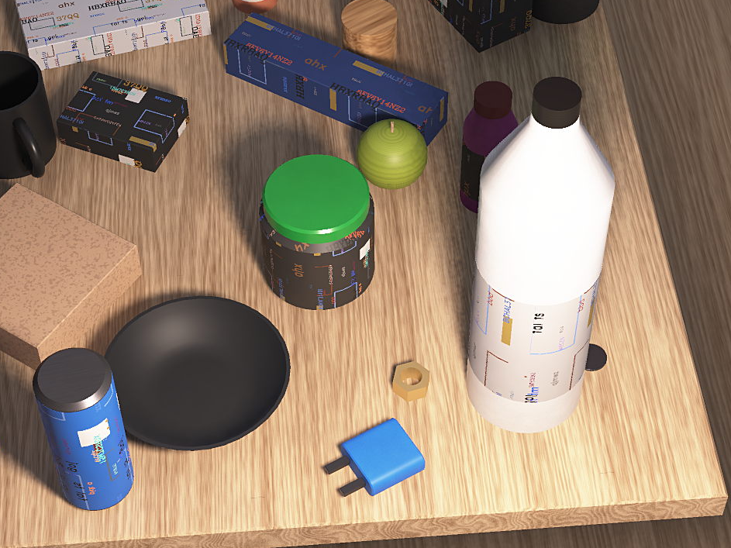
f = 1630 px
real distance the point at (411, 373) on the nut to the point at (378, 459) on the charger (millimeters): 90
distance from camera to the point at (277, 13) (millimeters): 1516
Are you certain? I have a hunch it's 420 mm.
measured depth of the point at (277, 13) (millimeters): 1516
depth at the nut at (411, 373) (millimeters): 1249
